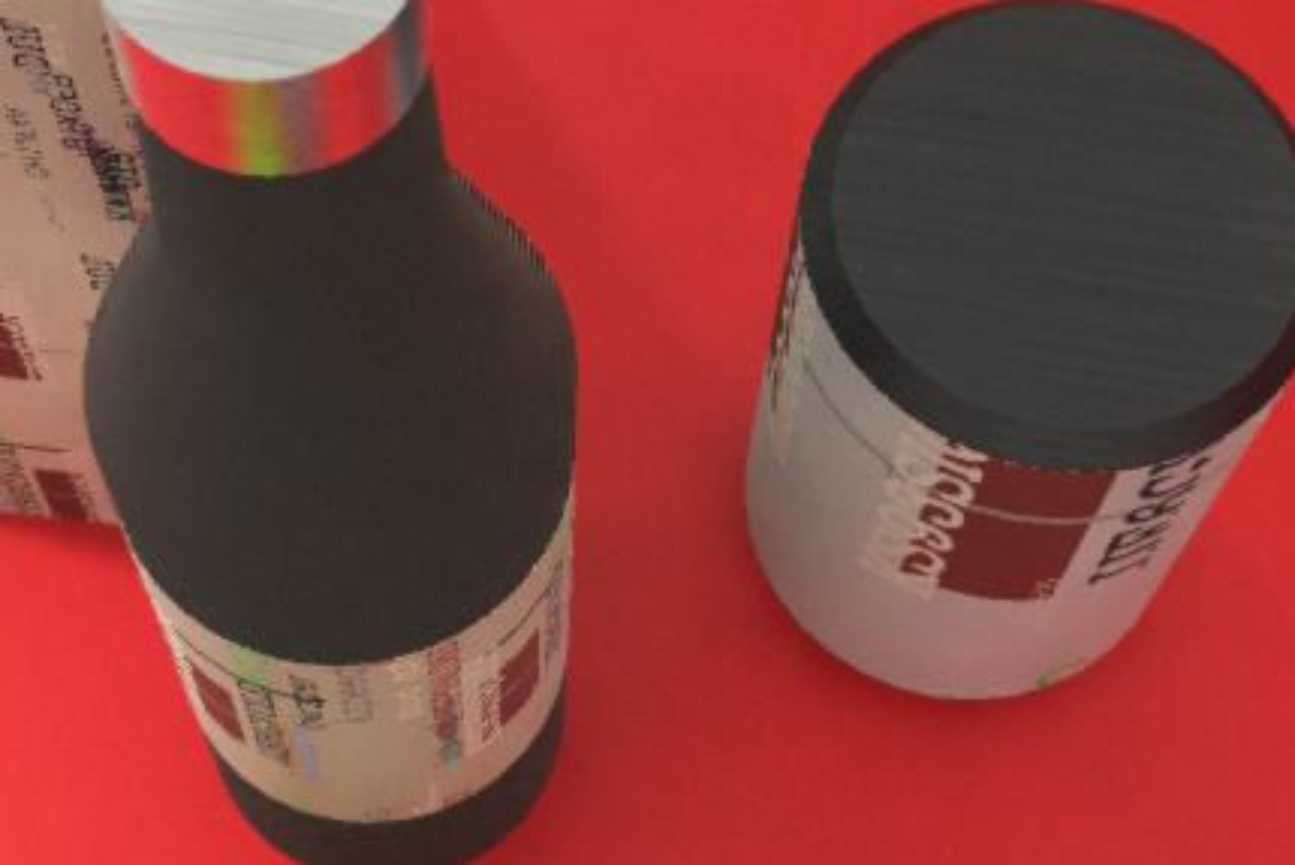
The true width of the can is 7.1cm.
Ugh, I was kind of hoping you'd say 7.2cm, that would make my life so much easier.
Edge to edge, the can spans 7.1cm.
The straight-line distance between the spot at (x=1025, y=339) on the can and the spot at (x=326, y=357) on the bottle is 11.5cm.
